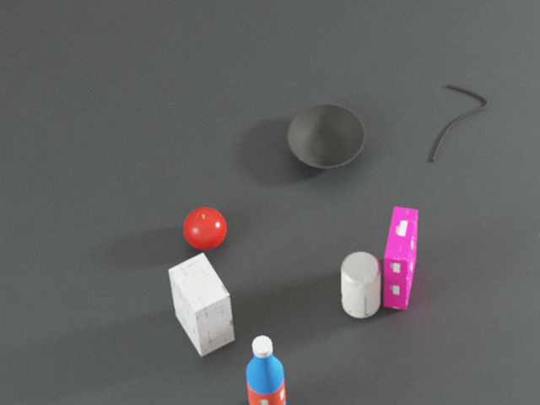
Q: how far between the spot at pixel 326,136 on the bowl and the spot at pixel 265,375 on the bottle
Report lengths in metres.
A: approx. 0.6 meters
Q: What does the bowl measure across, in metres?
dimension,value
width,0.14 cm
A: About 0.14 meters, going by the photo. Is 0.14 cm a typo?
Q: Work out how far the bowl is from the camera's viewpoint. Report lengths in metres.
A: approx. 3.7 meters
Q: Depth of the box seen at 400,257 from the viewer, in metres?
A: approx. 3.37 meters
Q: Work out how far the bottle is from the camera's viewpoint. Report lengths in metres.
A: approx. 3.27 meters
